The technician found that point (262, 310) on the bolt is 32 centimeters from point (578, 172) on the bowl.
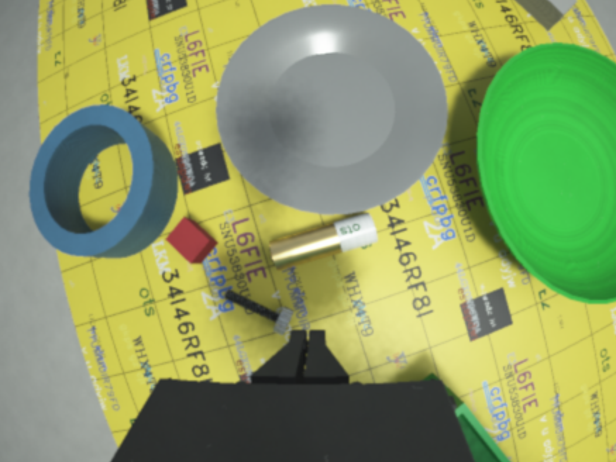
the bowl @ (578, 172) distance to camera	32 centimeters
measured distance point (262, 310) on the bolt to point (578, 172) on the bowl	32 centimeters
